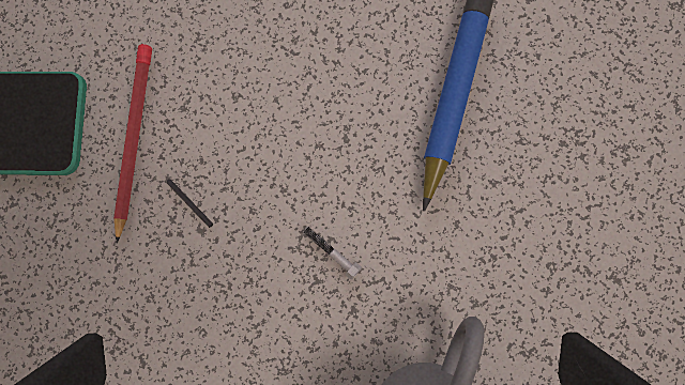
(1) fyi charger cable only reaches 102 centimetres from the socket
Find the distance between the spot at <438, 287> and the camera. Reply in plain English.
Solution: Seen from the camera, the spot at <438, 287> lies at a depth of 34.4 centimetres.
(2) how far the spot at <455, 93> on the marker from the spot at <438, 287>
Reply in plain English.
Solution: Straight-line distance, the spot at <455, 93> on the marker to the spot at <438, 287>: 12.4 centimetres.
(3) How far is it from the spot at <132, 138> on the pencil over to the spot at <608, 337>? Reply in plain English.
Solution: The distance from the spot at <132, 138> on the pencil to the spot at <608, 337> is 33.4 centimetres.
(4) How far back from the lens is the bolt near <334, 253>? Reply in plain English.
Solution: The distance from the camera to the bolt near <334, 253> is 34.5 centimetres.
